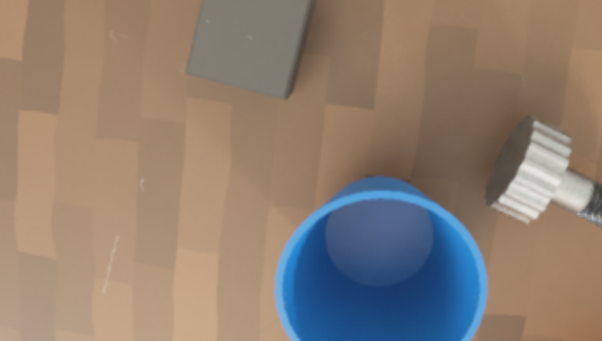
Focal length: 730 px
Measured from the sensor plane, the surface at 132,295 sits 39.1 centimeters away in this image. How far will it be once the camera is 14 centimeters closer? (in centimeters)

That would be 25.1 centimeters.

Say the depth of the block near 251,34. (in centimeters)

The camera is 32 centimeters from the block near 251,34.

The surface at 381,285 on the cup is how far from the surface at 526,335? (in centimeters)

Straight line: 8.6 centimeters.

